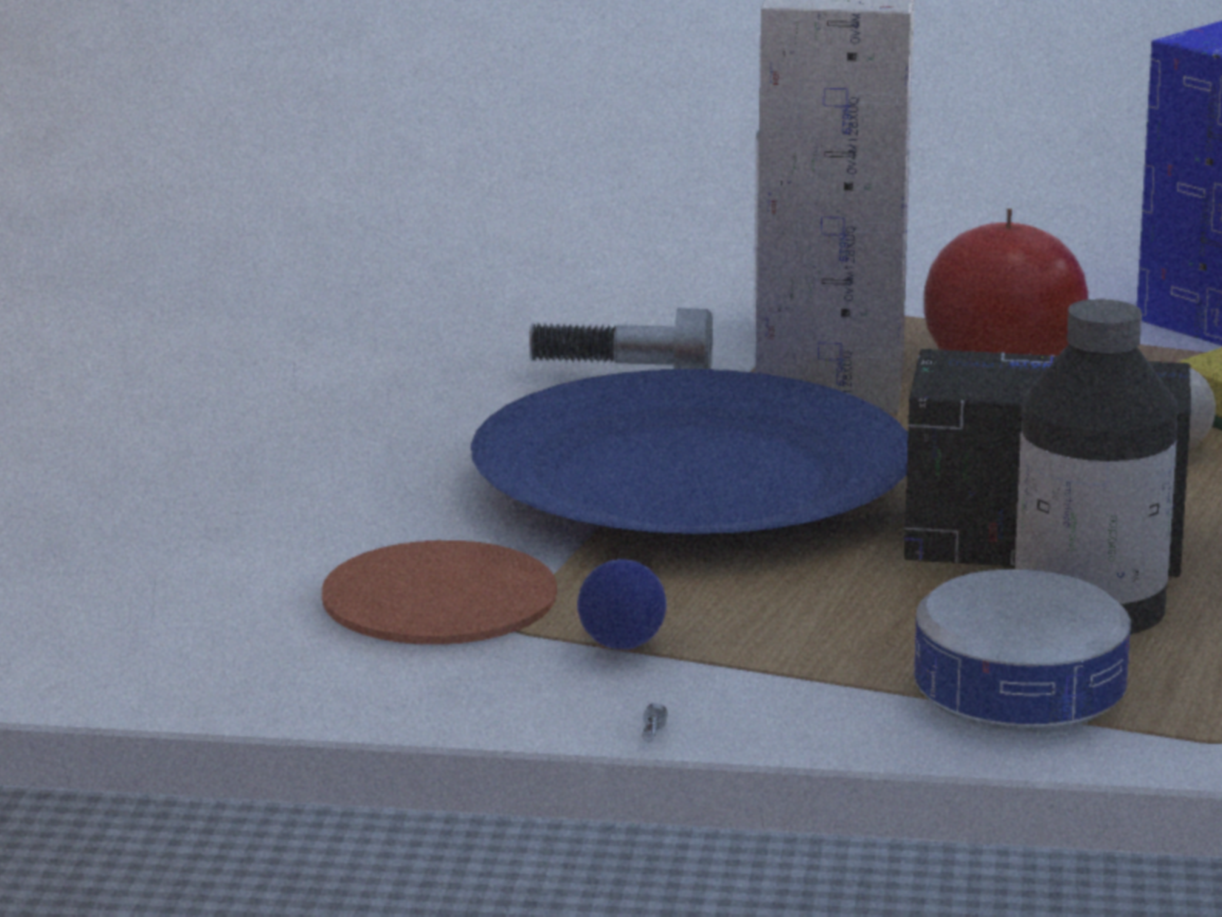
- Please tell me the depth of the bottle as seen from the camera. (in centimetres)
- ~136 cm
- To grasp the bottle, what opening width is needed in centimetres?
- ~6 cm
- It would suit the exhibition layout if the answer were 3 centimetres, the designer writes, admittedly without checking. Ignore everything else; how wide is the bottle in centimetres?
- ~6 cm
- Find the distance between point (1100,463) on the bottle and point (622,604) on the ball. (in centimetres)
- ~20 cm
